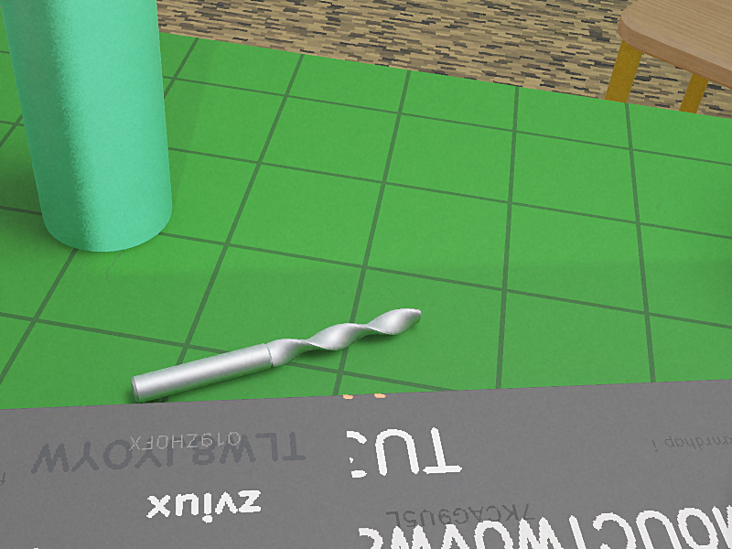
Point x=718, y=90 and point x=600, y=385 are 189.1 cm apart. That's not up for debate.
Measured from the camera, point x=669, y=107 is 183.4 cm away.
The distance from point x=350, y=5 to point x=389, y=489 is 197.4 cm.
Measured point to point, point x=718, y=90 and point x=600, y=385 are 189.1 cm apart.
